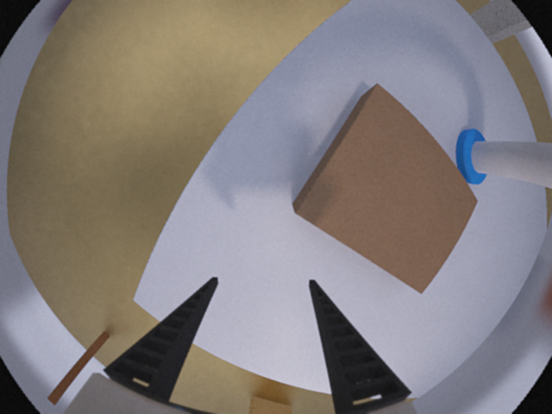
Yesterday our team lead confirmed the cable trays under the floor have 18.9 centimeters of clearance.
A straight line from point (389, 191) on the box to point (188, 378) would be 248.7 centimeters long.
